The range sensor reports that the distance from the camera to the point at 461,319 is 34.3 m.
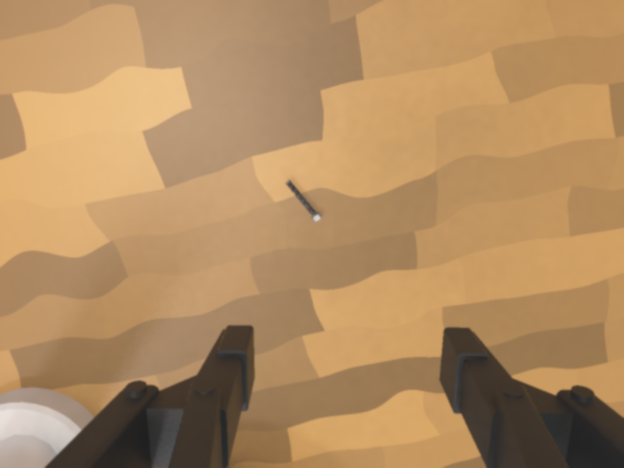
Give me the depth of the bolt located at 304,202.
31.3cm
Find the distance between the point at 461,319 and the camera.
Roughly 34.3cm. The 34.3 m figure must have the wrong number or unit.
